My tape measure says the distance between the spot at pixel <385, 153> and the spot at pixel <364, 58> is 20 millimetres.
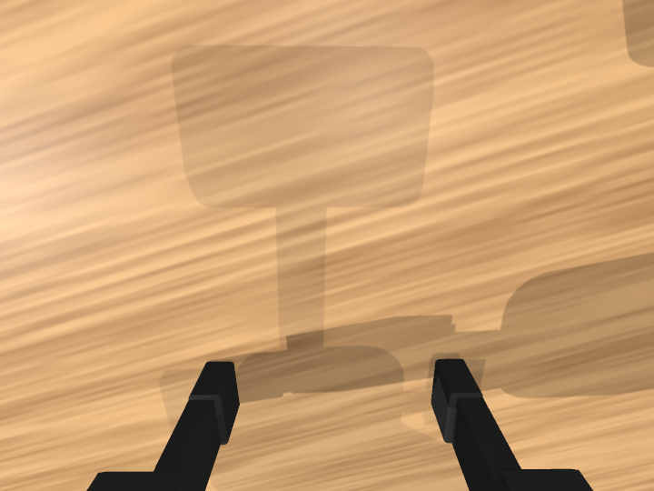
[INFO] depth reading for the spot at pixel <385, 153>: 79 millimetres
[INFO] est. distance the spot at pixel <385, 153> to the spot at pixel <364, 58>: 20 millimetres
